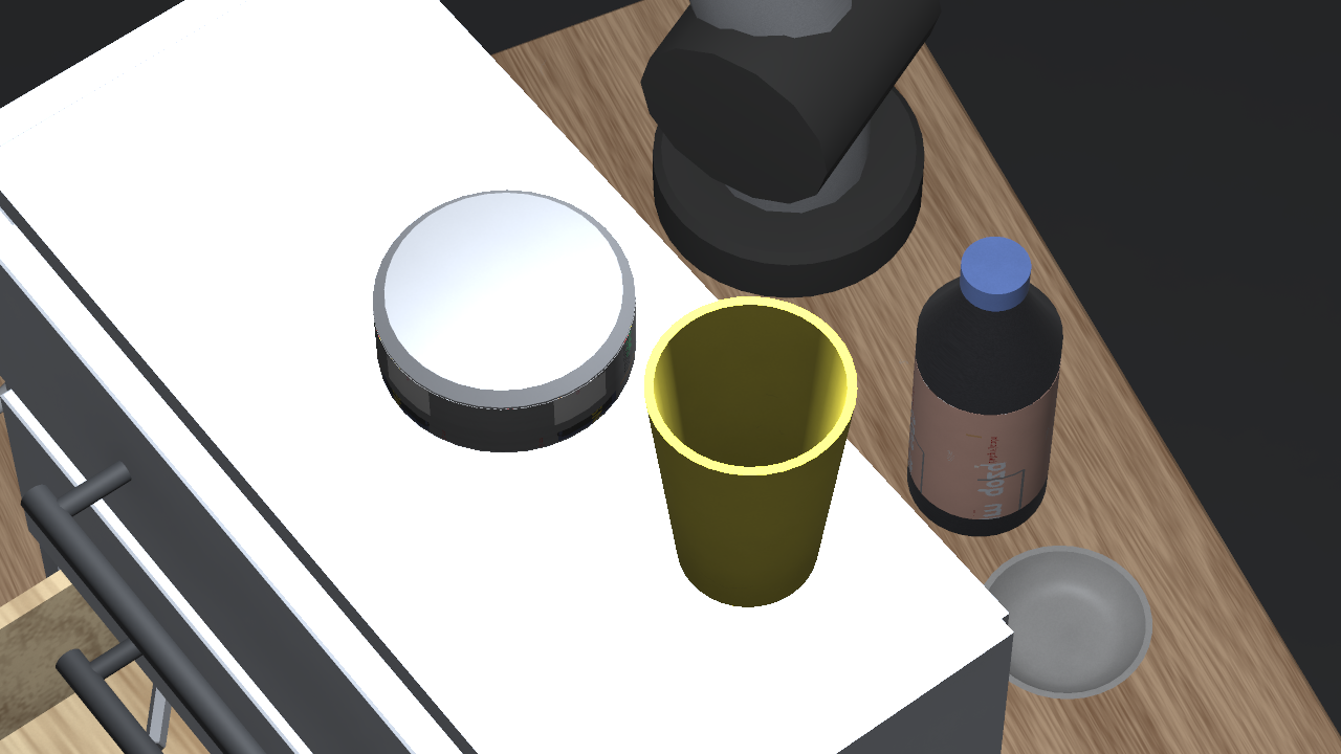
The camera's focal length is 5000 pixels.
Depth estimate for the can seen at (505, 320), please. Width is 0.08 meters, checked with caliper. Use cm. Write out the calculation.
True span: about 8.0 cm (from the question)
Edge pixels: (375, 330), (635, 312)
Span in pixels = sqrt((635 - 375)^2 + (330 - 312)^2) = 261 px
Depth = focal length * true span / span in pixels = 5000 * 8.0 / 261 = 153.3 cm
